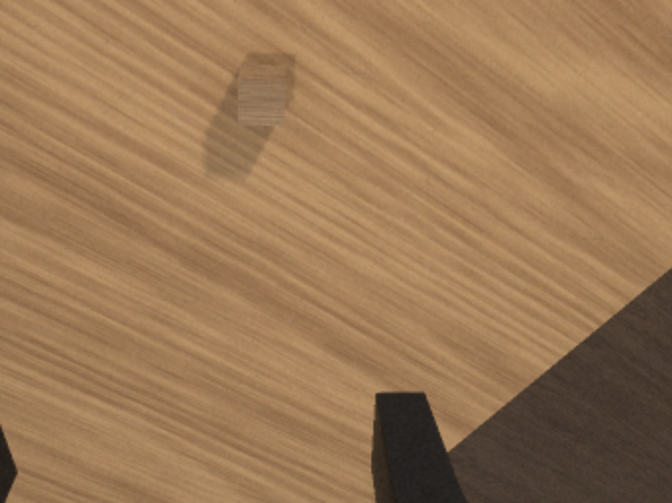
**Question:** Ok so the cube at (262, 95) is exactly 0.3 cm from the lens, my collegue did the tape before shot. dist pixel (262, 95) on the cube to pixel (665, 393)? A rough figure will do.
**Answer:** Just about 1.56 m.

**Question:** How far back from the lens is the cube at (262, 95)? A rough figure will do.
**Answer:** I think there's been a mix-up: it looks like 0.3 m, not 0.3 cm.

